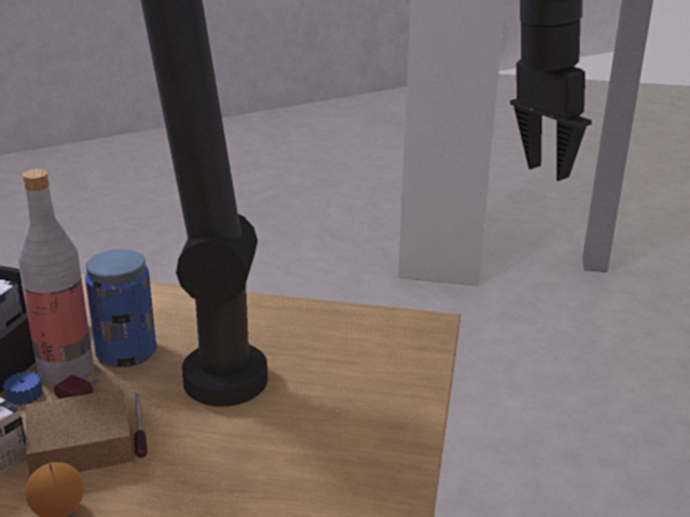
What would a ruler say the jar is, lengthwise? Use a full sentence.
Along its longest axis, the jar measures 0.165 m.
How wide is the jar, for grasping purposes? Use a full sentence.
In reality, the jar is 0.083 m wide.
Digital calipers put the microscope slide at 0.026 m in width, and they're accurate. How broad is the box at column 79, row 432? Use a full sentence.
The box at column 79, row 432 has a width of 0.118 m.
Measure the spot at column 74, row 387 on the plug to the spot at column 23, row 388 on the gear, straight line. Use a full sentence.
Between the spot at column 74, row 387 on the plug and the spot at column 23, row 388 on the gear, the distance is 0.069 m.
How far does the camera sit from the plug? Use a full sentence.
The range from the camera to the plug is 1.192 m.
